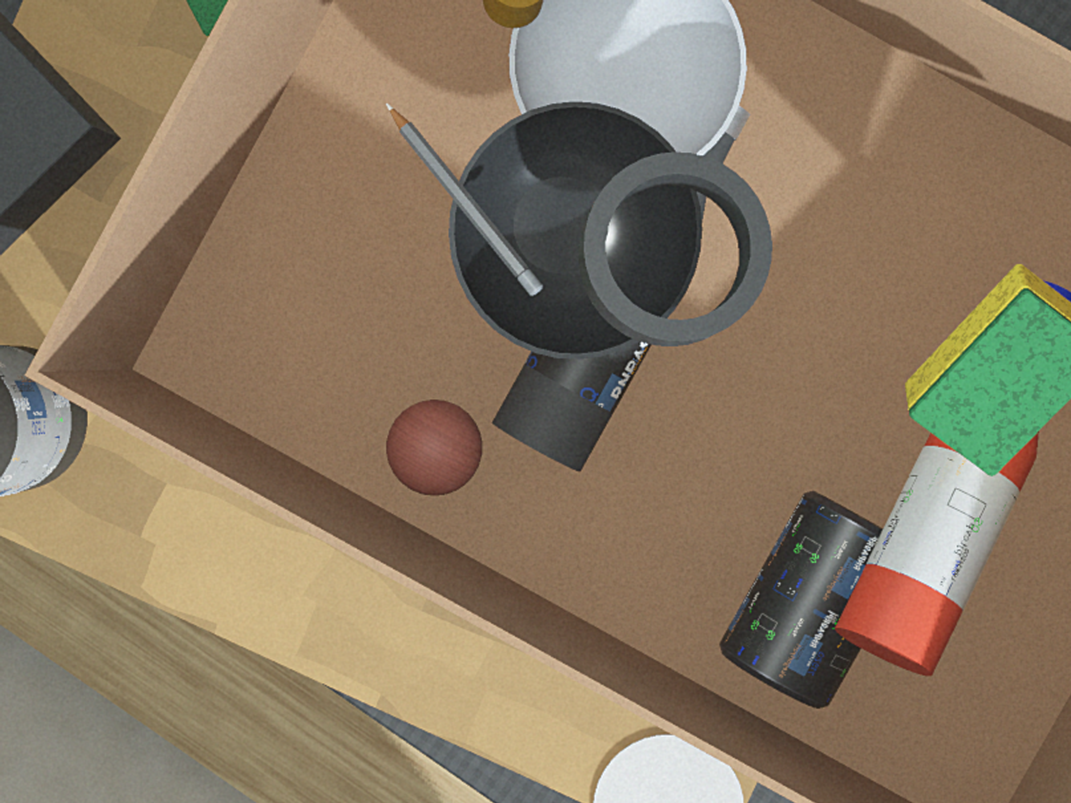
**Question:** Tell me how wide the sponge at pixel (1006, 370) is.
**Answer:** ~0.07 m.

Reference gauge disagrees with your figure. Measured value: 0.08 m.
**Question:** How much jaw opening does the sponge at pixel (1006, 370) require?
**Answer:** 0.08 m.

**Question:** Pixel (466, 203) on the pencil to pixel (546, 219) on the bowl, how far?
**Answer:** ~0.1 m.

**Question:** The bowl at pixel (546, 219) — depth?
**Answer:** ~1.5 m.

